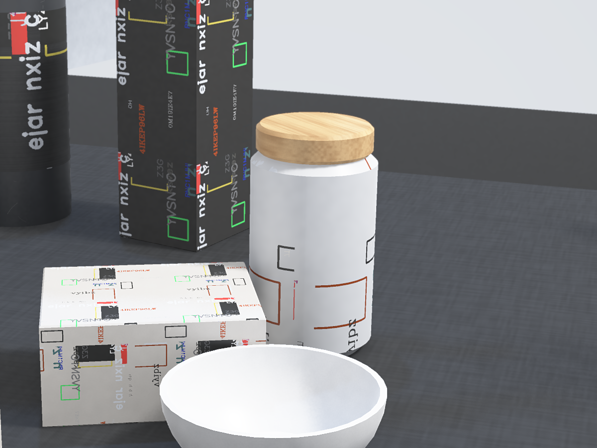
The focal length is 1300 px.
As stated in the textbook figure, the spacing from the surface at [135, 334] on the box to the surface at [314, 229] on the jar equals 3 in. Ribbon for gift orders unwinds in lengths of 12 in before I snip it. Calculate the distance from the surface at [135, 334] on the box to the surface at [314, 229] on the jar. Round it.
3 in
